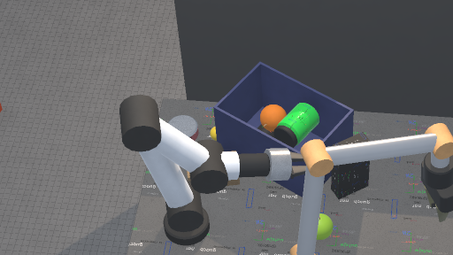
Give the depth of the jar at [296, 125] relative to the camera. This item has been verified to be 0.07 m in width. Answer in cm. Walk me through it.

Real size: about 7.0 cm (your figure)
Endpoints: (287, 115), (306, 134)
Size in pixels = sqrt((306 - 287)^2 + (134 - 115)^2) = 27 px
Focal length: about 1160 px
Distance = focal length * real size / size in pixels = 1160 * 7.0 / 27 = 300.7 cm
